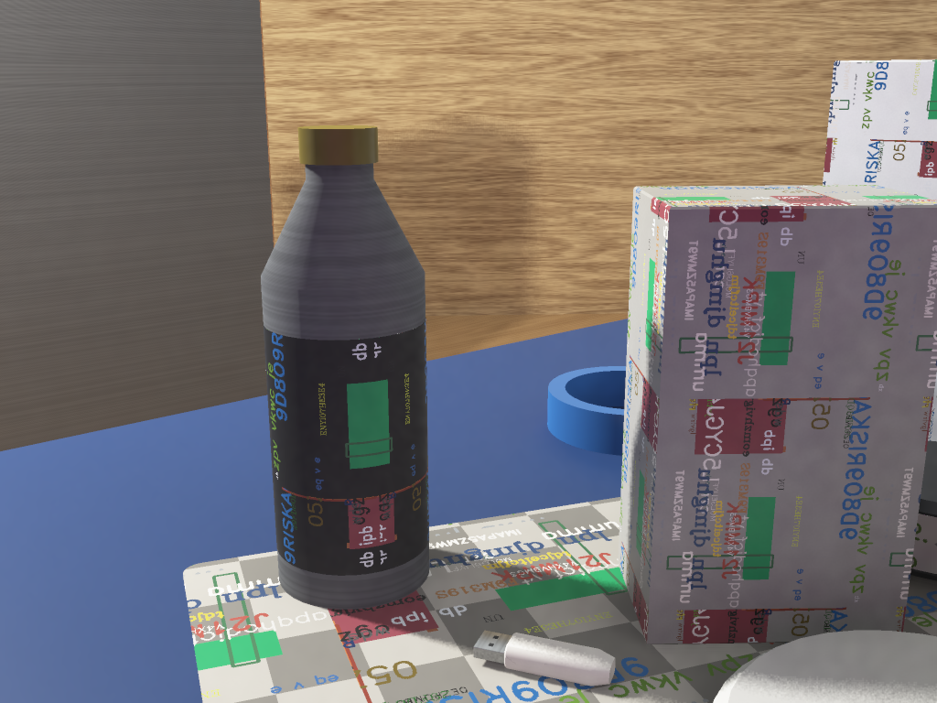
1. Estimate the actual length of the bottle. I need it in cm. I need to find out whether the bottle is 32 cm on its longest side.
about 18.8 cm
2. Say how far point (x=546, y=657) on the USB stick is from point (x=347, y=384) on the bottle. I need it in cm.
about 12.2 cm
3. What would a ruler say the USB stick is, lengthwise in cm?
about 5 cm
